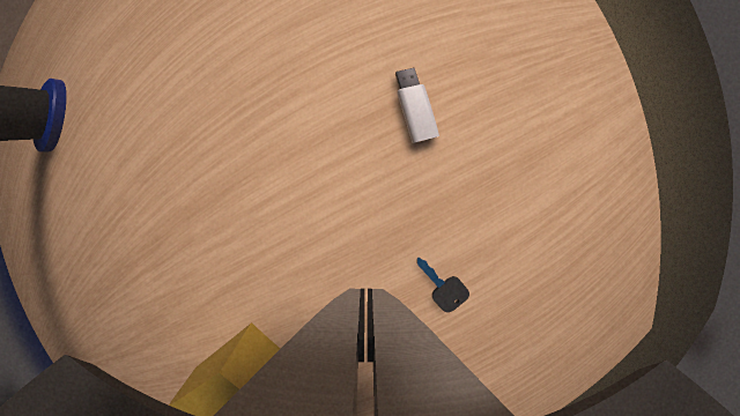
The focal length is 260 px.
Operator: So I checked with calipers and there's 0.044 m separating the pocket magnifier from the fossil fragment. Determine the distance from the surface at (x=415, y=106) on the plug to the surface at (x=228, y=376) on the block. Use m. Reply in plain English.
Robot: I get 0.199 m.
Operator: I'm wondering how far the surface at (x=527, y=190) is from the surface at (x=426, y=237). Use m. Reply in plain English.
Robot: I get 0.082 m.
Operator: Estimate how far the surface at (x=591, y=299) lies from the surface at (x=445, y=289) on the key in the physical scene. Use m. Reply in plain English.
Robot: Around 0.169 m.
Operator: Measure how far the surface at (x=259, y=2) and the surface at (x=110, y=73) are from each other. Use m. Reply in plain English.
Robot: Roughly 0.165 m in a straight line.
